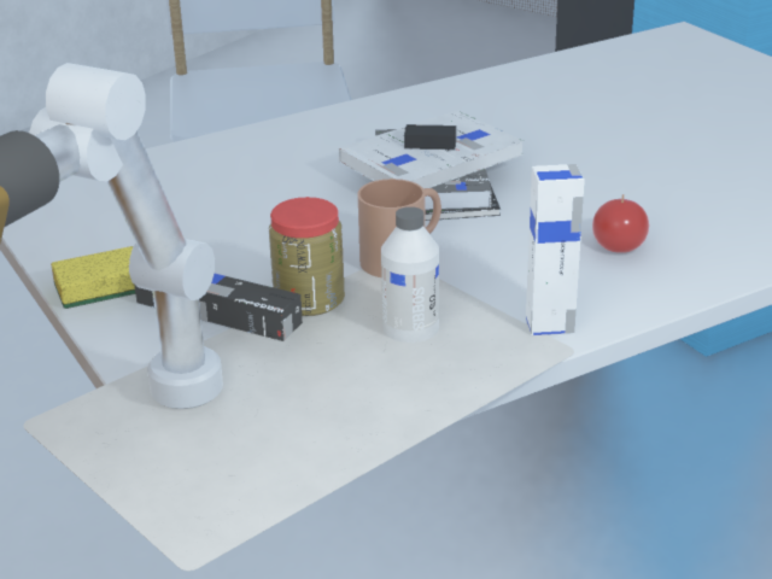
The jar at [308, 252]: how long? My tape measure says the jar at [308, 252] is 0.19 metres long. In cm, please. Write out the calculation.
Physical size ≈ 19.0 cm (from the question)
There's nothing to calculate: the length is 19.0 cm.
